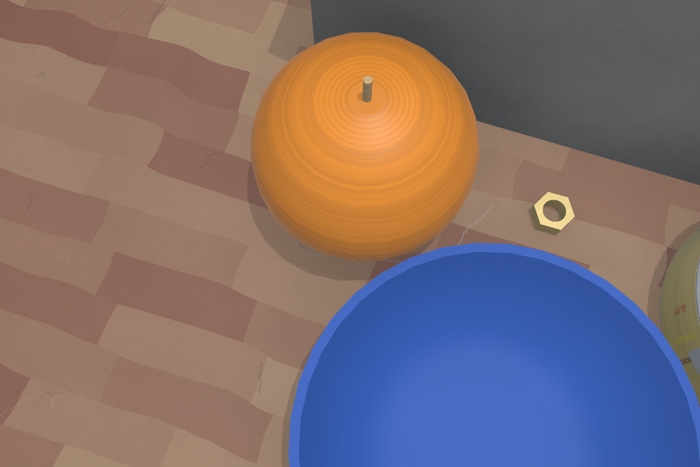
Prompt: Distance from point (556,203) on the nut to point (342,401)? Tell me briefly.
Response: approx 10.6 centimetres

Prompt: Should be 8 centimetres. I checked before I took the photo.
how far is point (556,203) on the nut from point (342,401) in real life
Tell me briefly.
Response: Straight line: 8 centimetres.

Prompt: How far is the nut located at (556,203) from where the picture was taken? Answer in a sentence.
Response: The camera is 19.3 centimetres from the nut located at (556,203).

